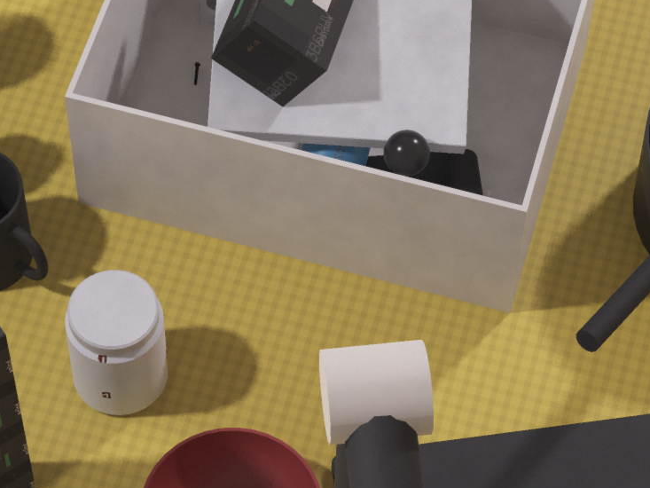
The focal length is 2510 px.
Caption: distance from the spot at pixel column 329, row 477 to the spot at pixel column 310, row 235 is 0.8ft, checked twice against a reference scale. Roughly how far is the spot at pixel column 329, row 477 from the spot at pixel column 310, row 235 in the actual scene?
0.8ft
